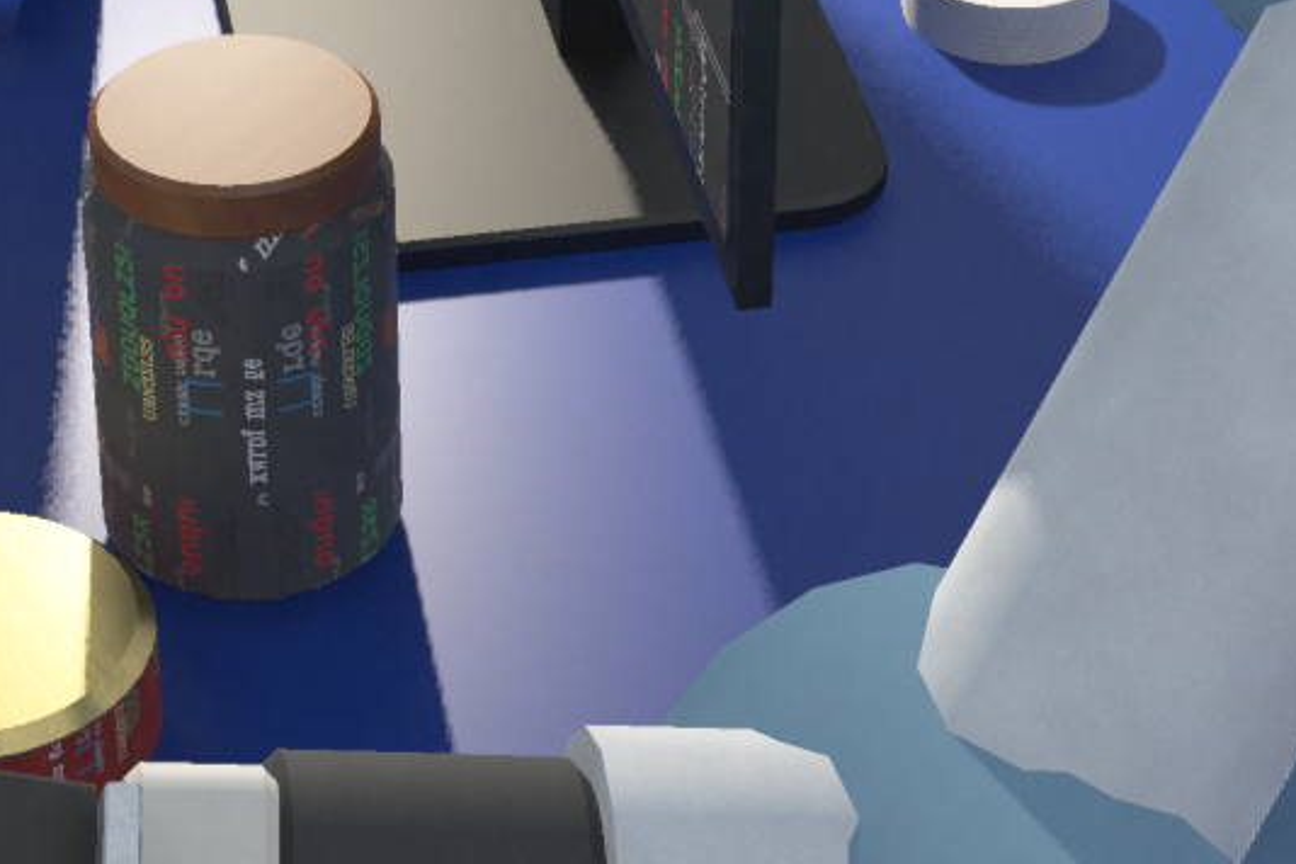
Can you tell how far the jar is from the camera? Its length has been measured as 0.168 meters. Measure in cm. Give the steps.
Real size: about 16.8 cm (as stated)
Edge pixels: (233, 35), (249, 600)
Size in the image = sqrt((249 - 233)^2 + (600 - 35)^2) = 565 px
Focal length: about 4320 px
Depth = focal length * real size / size in the image = 4320 * 16.8 / 565 = 128.5 cm
